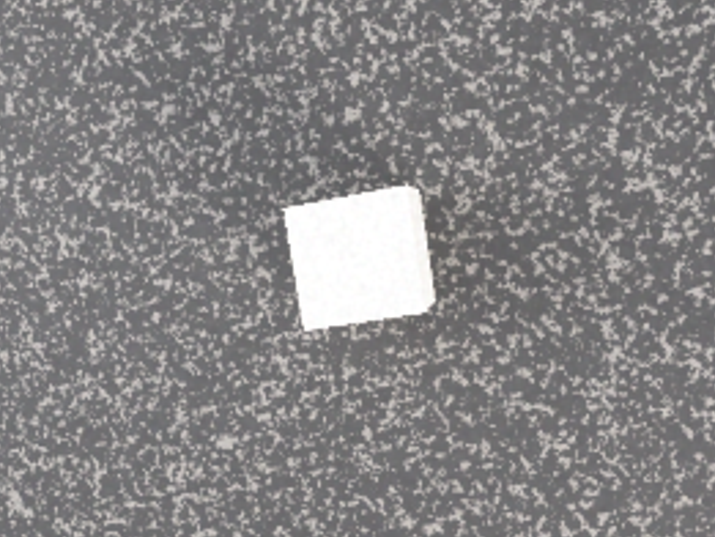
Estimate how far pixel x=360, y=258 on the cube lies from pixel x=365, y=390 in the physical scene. approximately 79 millimetres
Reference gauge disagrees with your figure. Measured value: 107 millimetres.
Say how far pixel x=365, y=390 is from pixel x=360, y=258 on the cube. 107 millimetres
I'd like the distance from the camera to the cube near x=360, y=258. approximately 477 millimetres
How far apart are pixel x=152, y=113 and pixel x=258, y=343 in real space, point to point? approximately 157 millimetres
